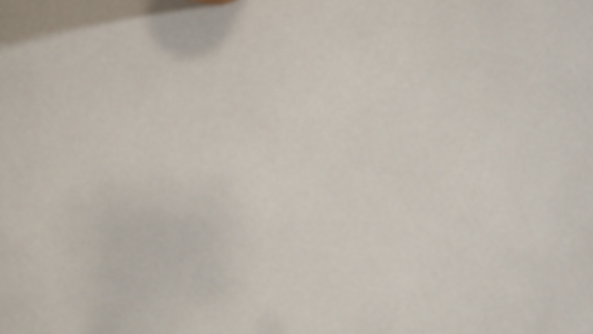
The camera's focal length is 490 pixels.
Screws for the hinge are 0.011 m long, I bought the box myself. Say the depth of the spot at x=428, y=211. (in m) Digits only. 0.203
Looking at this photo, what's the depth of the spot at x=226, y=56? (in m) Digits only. 0.179
